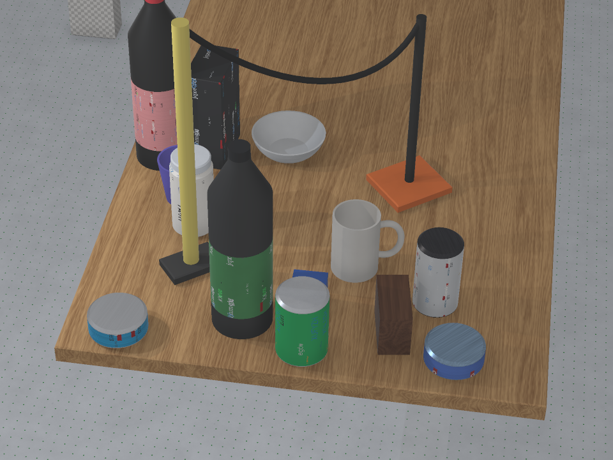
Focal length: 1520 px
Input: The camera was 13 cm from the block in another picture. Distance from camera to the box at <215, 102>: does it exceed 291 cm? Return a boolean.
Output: False
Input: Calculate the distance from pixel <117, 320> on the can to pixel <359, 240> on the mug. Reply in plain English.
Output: Pixel <117, 320> on the can and pixel <359, 240> on the mug are 36 cm apart.
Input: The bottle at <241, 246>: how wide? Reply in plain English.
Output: The physical width of the bottle at <241, 246> comes out to 9 cm.
